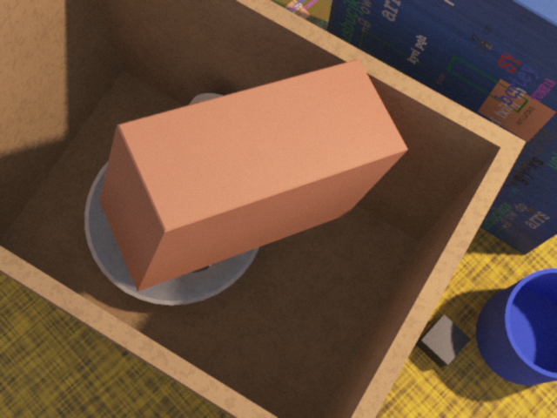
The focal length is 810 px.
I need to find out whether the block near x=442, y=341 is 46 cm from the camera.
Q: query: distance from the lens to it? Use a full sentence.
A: The range from the camera to the block near x=442, y=341 is 59.3 cm.
